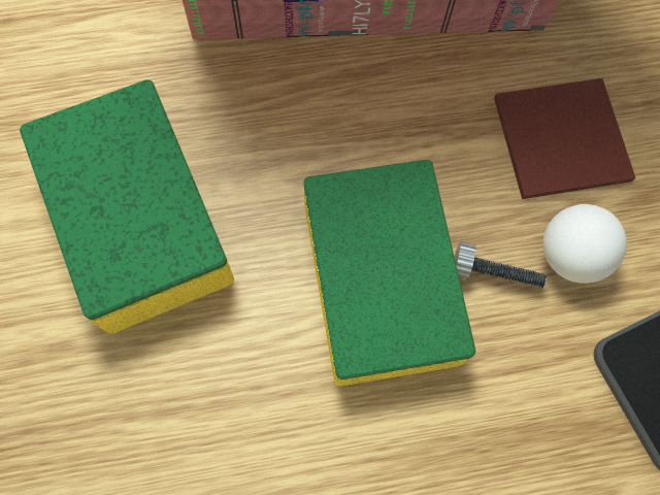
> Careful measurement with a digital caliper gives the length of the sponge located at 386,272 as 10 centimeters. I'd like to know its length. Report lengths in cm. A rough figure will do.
10 centimeters
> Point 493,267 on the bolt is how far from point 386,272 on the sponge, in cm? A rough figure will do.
~6 centimeters
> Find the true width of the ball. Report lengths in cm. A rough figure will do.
~4 centimeters
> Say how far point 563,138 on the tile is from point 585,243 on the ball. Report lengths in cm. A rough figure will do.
~8 centimeters
